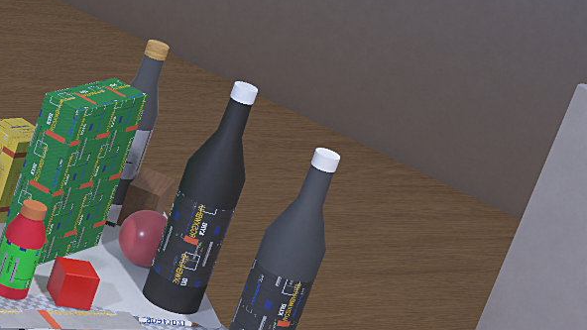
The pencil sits 274 cm from the camera.
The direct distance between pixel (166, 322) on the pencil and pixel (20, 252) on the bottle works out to 22 cm.
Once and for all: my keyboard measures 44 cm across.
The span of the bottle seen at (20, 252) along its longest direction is 12 cm.
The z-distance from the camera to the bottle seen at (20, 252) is 265 cm.
